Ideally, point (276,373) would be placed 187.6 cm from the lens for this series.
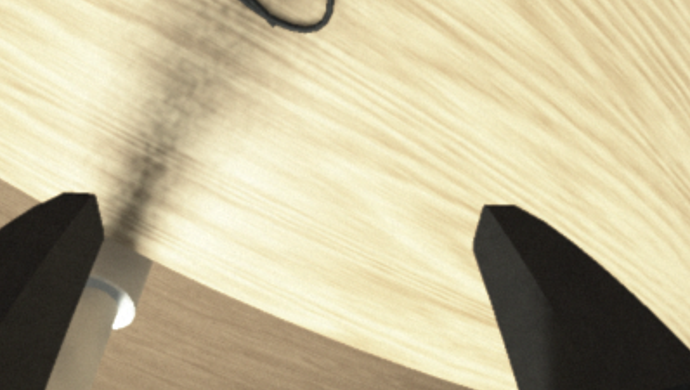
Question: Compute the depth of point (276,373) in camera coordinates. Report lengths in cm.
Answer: 170 cm

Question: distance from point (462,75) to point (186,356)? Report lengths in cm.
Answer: 155.8 cm

